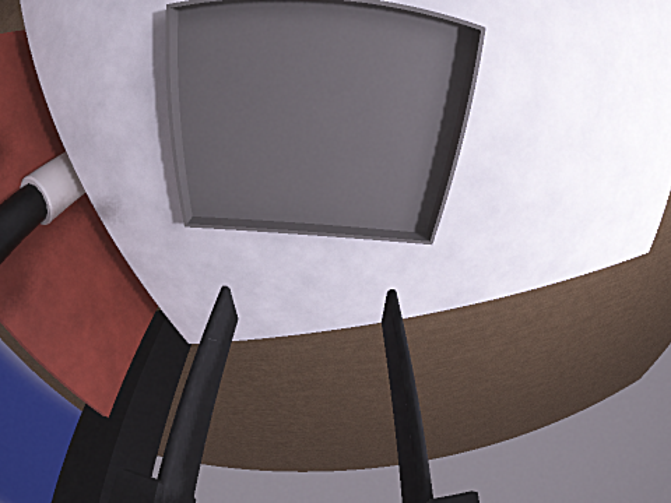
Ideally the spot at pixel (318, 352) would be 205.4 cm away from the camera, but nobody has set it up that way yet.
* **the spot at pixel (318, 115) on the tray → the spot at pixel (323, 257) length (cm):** 18.5
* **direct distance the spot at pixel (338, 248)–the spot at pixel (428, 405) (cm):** 223
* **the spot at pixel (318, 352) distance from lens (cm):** 157.5
